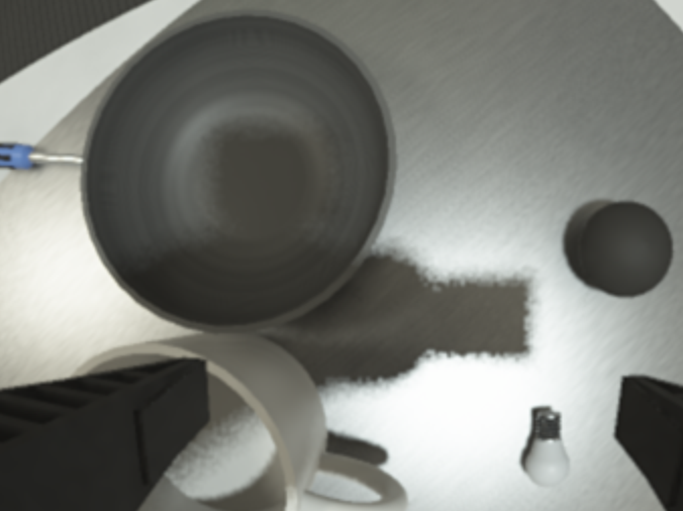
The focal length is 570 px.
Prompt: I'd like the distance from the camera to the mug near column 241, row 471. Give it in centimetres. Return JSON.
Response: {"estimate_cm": 24.7}

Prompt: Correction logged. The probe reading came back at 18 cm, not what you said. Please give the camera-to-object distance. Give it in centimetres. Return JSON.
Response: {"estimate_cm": 18}

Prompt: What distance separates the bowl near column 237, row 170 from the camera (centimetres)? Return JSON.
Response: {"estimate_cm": 18.8}

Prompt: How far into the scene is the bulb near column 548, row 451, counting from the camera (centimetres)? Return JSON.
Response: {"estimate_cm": 16.3}

